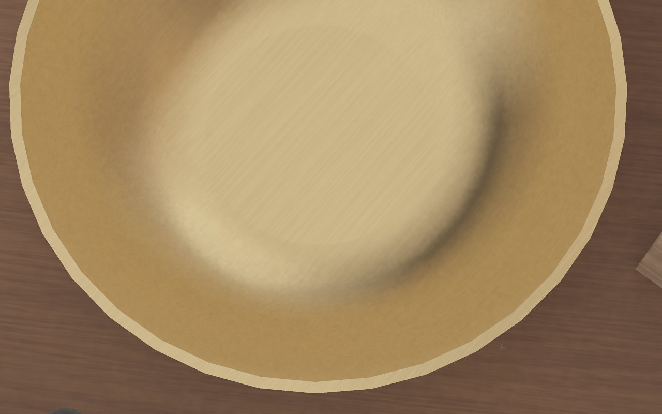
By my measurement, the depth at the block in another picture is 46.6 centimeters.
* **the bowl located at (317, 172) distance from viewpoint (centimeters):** 49.5
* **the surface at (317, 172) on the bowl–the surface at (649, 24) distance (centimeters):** 11.3
